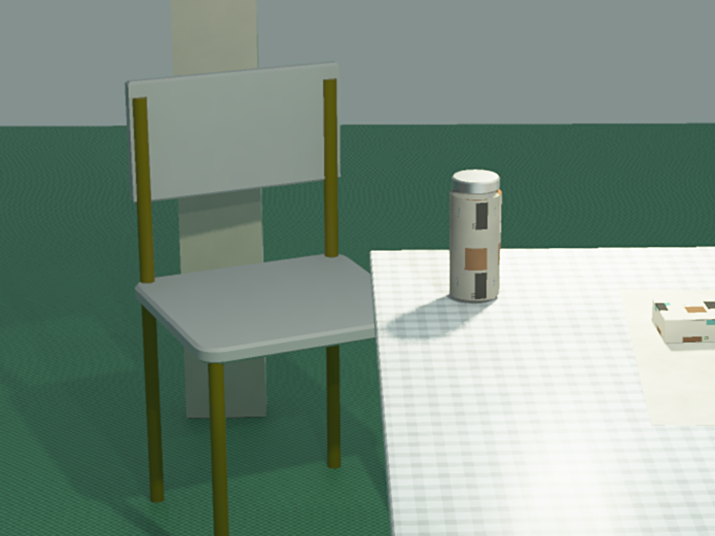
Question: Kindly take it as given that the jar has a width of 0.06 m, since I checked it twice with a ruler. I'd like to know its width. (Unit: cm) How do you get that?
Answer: True span = 6.0 cm, as given
Answer: 6.0 cm
